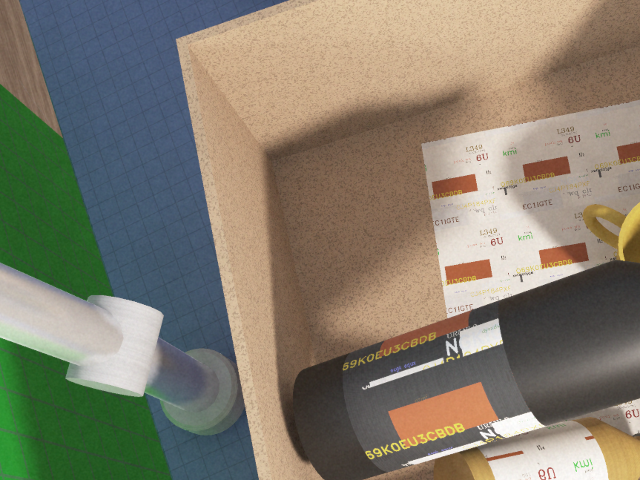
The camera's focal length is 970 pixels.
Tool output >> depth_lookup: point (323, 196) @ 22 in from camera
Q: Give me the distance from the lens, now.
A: 22 in
